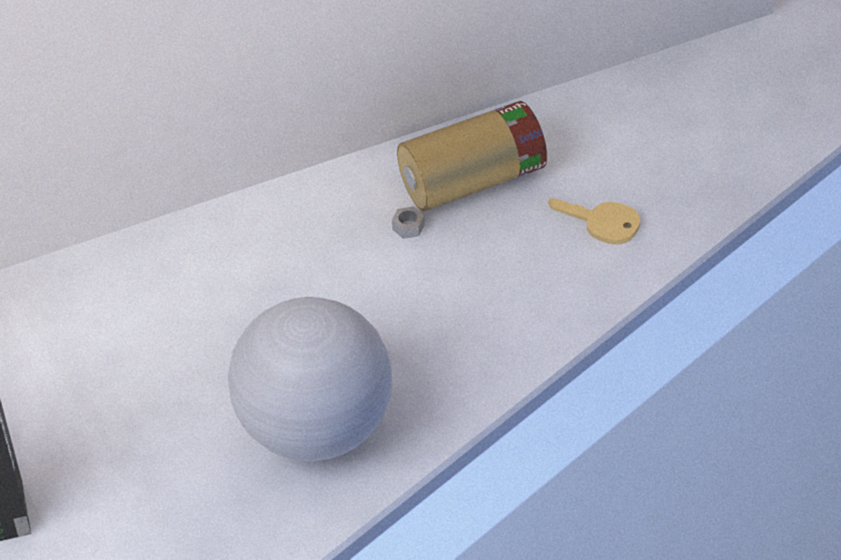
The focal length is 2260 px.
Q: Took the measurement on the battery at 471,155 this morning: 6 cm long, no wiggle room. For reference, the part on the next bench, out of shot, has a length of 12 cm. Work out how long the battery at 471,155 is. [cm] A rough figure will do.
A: 6 cm, going by the figure you gave.
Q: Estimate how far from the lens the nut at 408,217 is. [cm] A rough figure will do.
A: 92 cm.
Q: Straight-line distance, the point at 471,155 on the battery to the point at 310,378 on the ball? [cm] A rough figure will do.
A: It comes to 15 cm.
